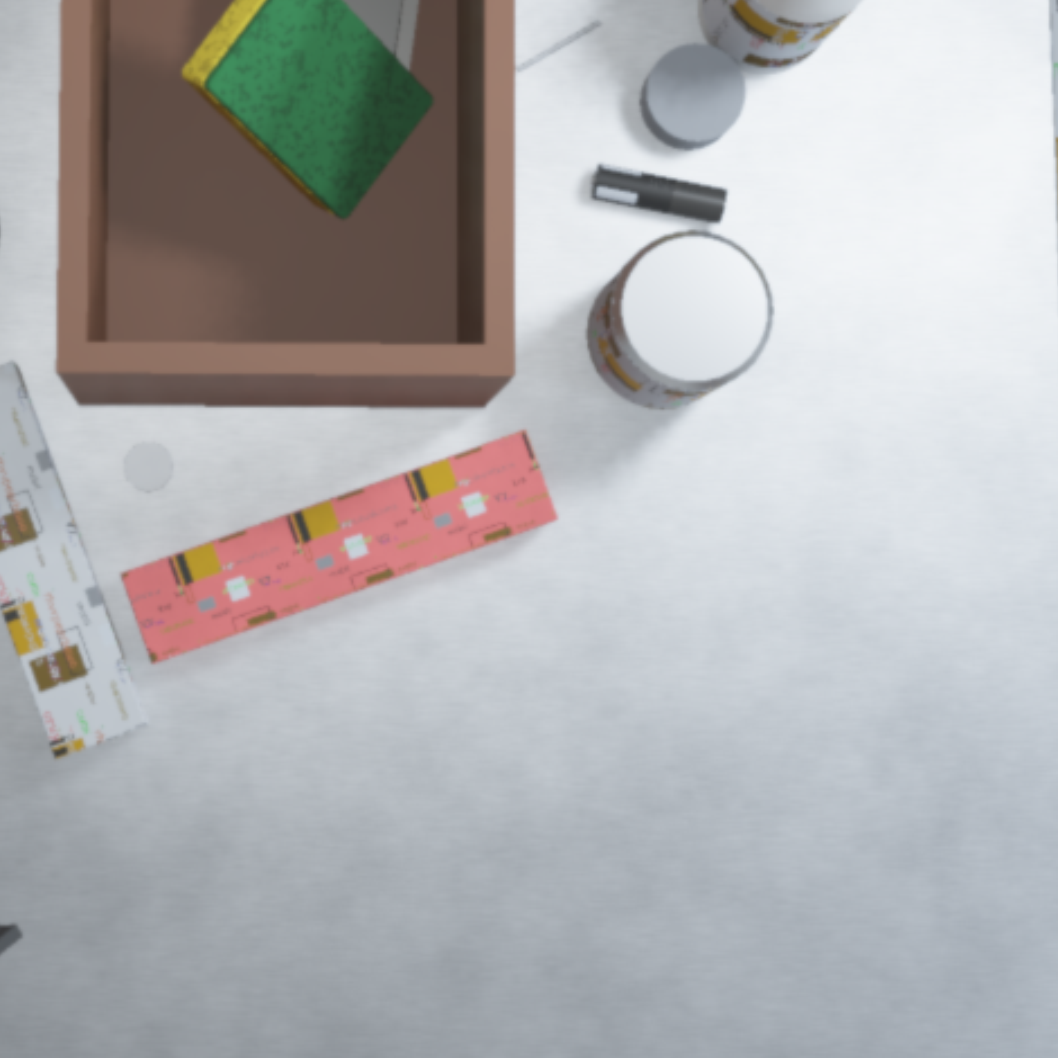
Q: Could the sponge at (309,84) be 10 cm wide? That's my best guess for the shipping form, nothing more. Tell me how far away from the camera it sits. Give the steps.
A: Actual span ≈ 7.6 cm
Endpoints: (253, 143), (366, 27)
Apparent span = √((366 − 253)² + (143 − 27)²) = 162 px
Focal length ≈ 2880 px
Distance from the camera = focal length × actual span / apparent span = 2880 × 7.6 / 162 = 135.1 cm
